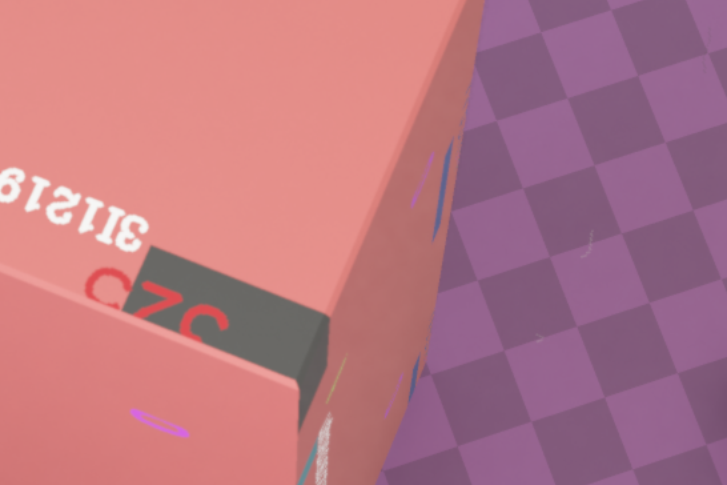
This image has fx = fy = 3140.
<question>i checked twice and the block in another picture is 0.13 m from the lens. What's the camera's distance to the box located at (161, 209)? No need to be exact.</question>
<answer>0.4 m</answer>
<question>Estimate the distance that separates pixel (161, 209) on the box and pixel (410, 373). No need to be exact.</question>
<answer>0.18 m</answer>
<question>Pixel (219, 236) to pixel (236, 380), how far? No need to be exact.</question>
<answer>0.02 m</answer>
